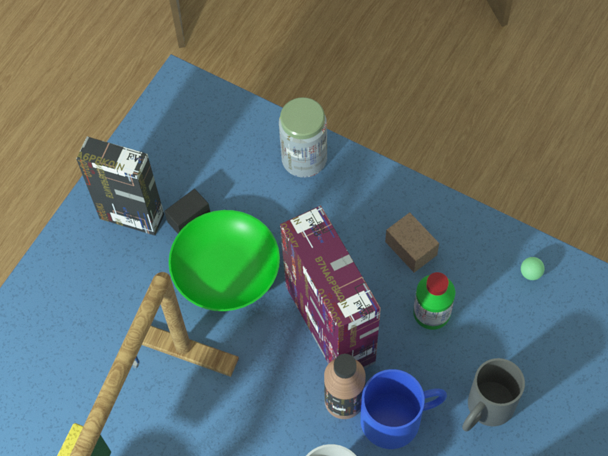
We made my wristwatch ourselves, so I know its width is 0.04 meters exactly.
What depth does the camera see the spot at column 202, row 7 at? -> 2.78 meters
